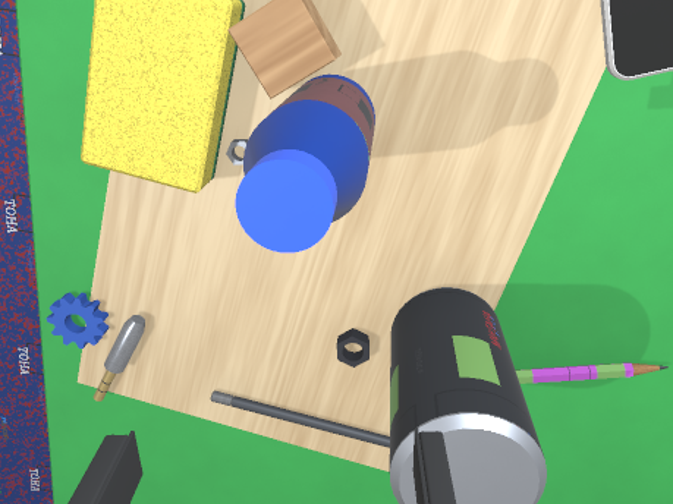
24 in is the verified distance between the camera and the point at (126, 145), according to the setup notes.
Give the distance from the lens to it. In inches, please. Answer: 24 in
